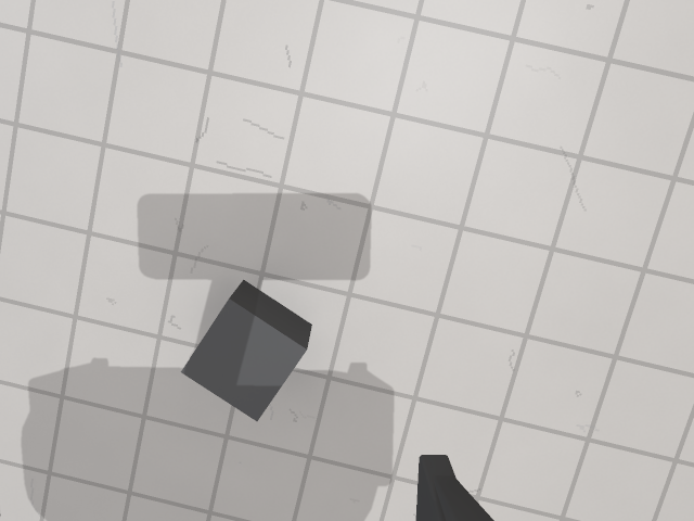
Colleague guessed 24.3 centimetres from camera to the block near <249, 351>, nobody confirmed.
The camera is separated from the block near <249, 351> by 19.1 centimetres.
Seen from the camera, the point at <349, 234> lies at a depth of 21.2 centimetres.
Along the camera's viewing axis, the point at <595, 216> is 21.1 centimetres out.
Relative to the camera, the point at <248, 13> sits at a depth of 20 centimetres.
